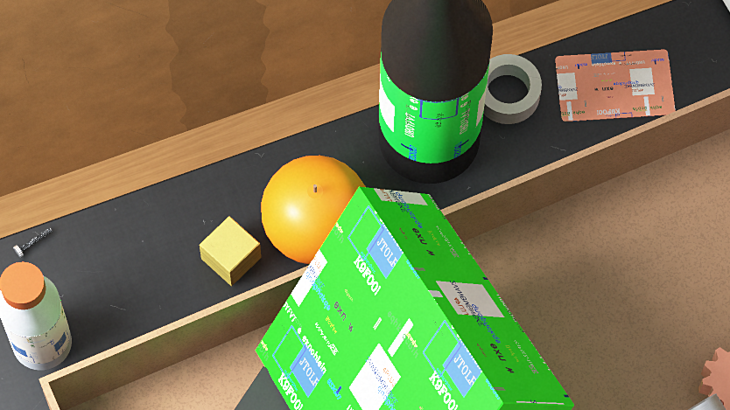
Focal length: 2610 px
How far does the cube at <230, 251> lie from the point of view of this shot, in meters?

About 1.88 m.

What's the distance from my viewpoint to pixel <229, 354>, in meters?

About 1.88 m.

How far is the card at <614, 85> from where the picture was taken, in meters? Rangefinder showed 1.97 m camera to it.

1.97 m.

